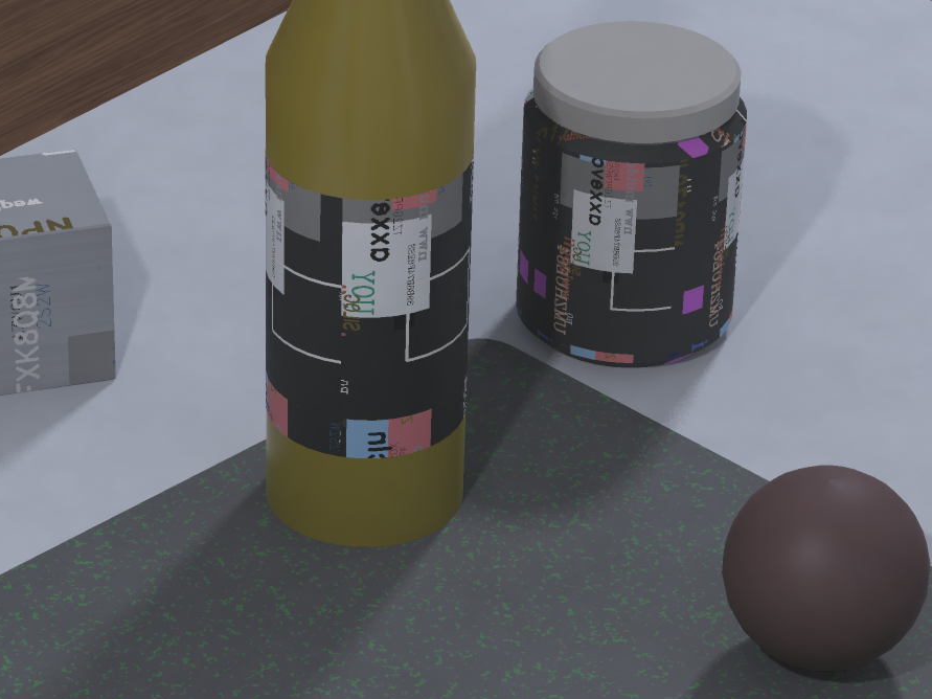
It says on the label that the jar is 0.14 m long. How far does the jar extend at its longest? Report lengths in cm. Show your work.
Actual size = 14.0 cm (given)
There's nothing to calculate: the length is 14.0 cm.
